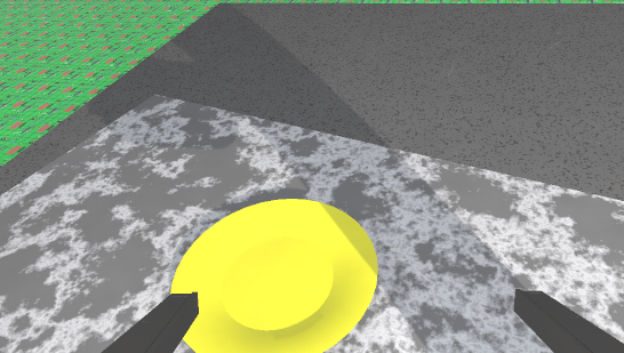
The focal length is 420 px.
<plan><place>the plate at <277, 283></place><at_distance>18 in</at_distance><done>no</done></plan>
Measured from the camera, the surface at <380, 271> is 12.5 in away.
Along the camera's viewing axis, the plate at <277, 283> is 12.5 in out.
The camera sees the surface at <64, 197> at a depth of 17.5 in.
